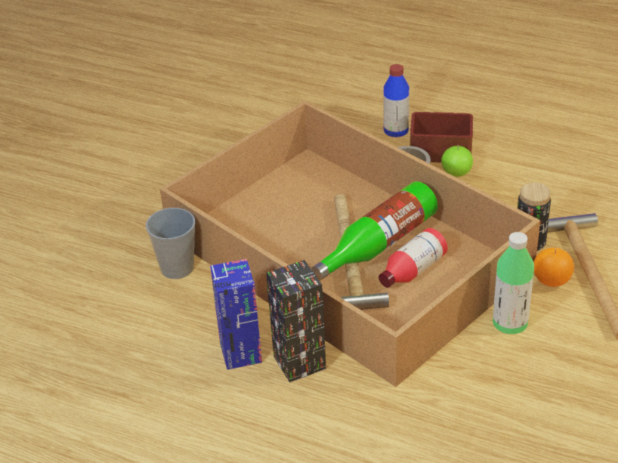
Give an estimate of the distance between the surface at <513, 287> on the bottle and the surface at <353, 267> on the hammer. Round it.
Approx. 1 ft
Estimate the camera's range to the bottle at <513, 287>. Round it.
Approx. 7 ft
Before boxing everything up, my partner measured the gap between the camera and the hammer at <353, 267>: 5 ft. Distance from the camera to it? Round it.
5 ft
